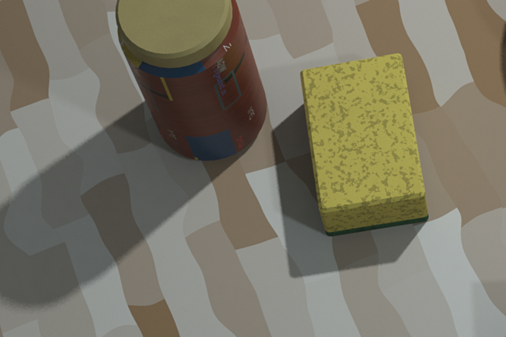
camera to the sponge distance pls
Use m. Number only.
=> 1.02
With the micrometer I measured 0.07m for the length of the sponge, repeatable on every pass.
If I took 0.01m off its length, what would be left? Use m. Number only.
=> 0.06
